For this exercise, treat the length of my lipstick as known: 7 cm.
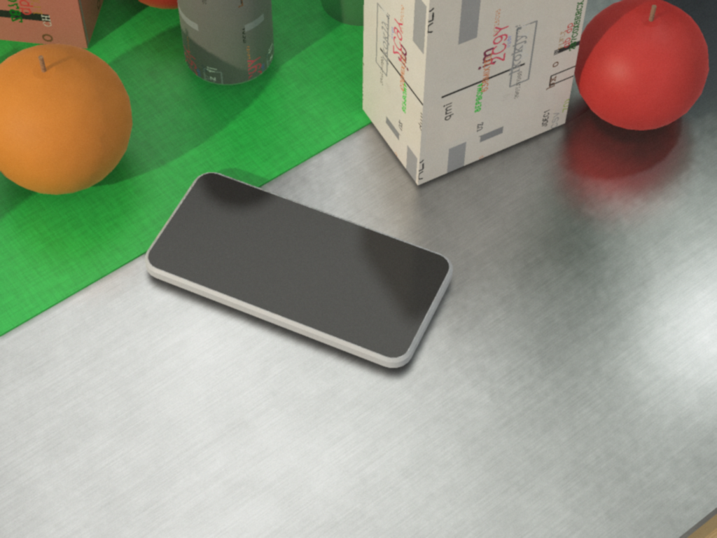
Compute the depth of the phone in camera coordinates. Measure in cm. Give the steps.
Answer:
Physical size ≈ 15.3 cm
Edge pixels: (170, 216), (432, 317)
Size in pixels = √((432 − 170)² + (317 − 216)²) = 281 px
Focal length ≈ 1470 px
Distance = focal length × physical size ÷ size in pixels = 1470 × 15.3 ÷ 281 = 80.0 cm
